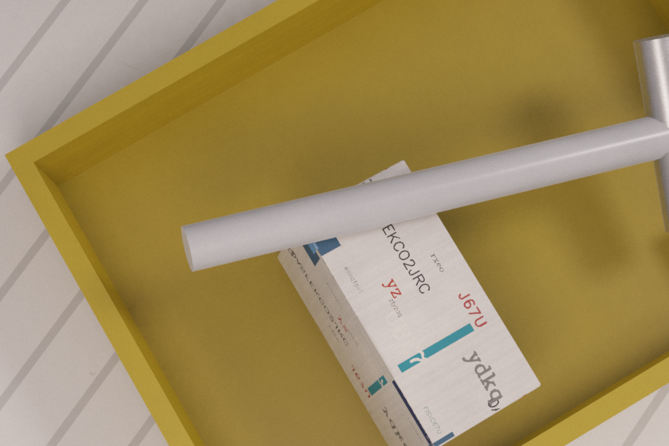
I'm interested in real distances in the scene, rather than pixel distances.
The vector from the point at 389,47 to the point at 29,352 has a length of 29 cm.
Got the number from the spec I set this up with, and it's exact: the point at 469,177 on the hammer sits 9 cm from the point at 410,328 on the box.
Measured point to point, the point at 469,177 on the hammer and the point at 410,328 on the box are 9 cm apart.
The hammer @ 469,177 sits 84 cm from the camera.
